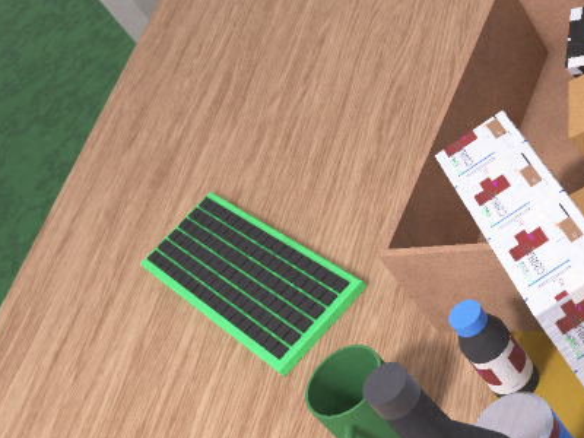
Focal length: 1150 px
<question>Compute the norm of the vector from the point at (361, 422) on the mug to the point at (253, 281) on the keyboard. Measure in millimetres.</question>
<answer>364</answer>
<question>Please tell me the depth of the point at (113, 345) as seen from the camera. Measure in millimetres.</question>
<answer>1419</answer>
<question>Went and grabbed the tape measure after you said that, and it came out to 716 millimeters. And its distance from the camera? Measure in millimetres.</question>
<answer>716</answer>
